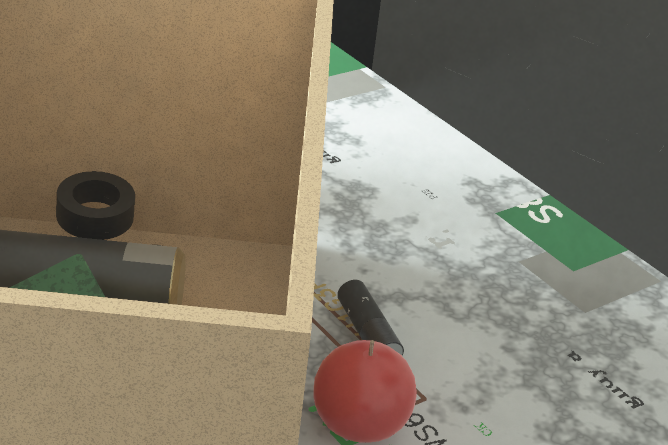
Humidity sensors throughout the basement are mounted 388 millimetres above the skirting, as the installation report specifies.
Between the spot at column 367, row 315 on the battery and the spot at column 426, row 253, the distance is 120 millimetres.
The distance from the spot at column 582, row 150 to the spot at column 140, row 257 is 1772 millimetres.
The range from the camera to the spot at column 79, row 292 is 731 millimetres.
